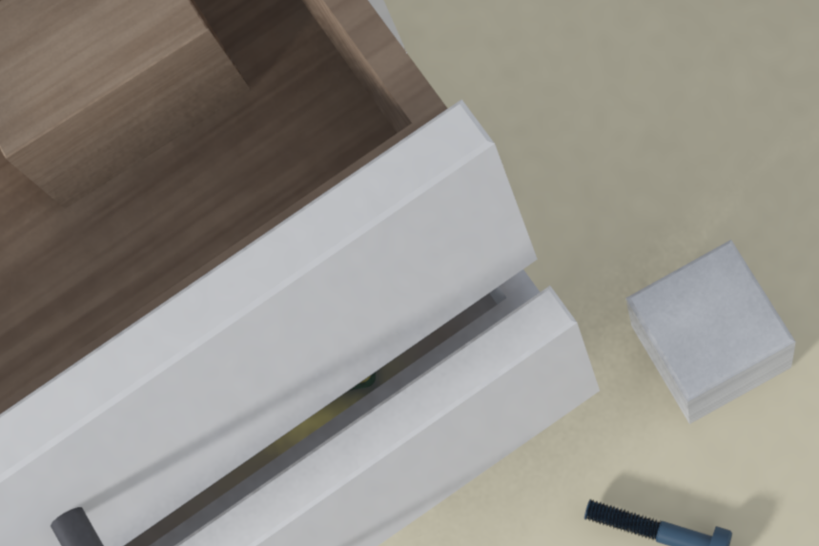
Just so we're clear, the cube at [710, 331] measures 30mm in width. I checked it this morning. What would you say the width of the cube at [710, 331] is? 30mm
